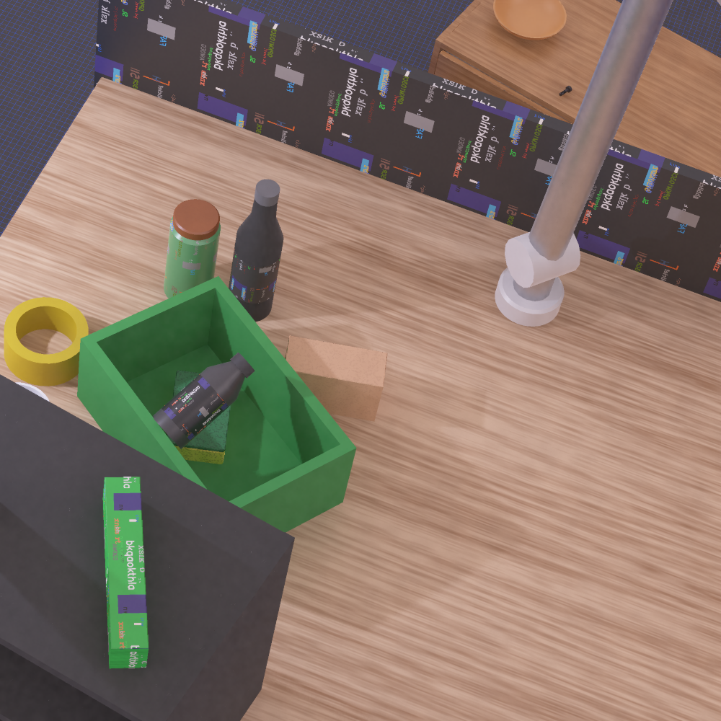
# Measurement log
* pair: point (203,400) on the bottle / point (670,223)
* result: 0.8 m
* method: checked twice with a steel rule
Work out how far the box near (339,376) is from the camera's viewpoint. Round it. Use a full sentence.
The depth of the box near (339,376) is 2.9 m.
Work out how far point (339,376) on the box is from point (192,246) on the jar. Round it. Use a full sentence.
The 3D distance between point (339,376) on the box and point (192,246) on the jar comes to 0.3 m.
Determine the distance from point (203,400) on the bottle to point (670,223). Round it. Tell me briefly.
Straight-line distance, point (203,400) on the bottle to point (670,223): 0.8 m.
